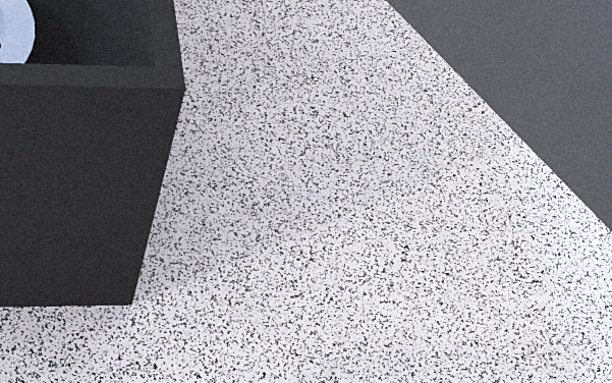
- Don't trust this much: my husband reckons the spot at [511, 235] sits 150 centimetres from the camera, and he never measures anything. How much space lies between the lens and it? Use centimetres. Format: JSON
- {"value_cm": 89.5}
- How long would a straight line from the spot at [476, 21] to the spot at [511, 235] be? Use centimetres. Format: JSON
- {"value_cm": 111.4}
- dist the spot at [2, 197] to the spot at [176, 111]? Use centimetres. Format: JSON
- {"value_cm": 9.3}
